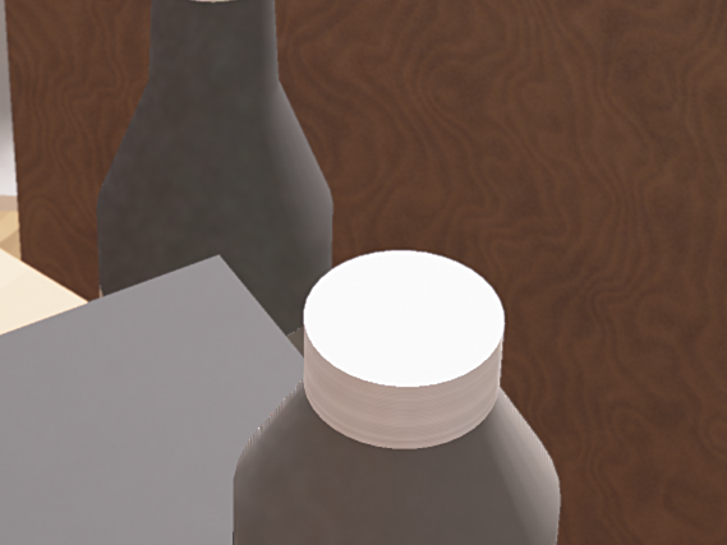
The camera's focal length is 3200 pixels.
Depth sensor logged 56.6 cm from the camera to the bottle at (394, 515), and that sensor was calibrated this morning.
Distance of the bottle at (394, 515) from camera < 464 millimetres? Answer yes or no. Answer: No
